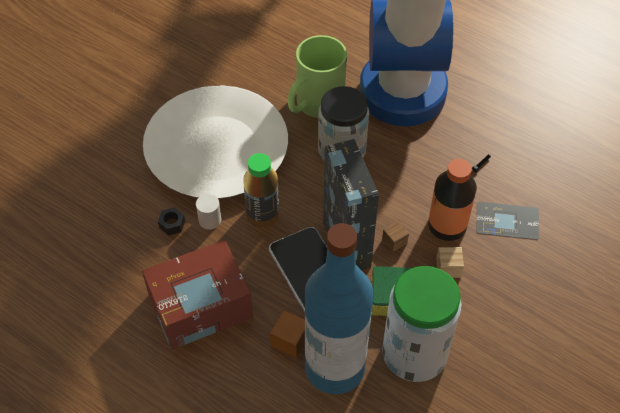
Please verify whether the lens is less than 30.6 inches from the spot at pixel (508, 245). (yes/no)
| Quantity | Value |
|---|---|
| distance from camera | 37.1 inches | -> No
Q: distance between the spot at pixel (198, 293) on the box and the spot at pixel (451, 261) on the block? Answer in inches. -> 9.5
